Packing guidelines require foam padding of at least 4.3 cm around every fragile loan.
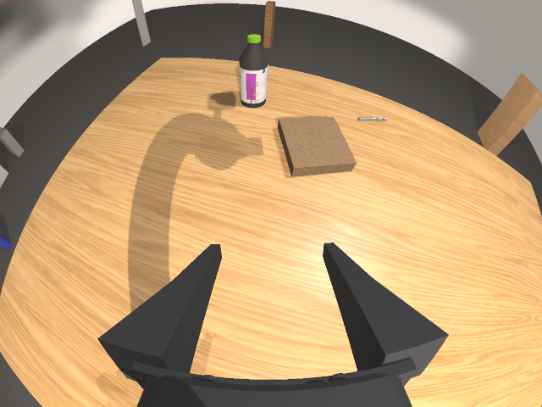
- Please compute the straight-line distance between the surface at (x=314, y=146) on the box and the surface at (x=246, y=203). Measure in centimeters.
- 18.8 cm
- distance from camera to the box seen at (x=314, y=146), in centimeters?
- 45.9 cm
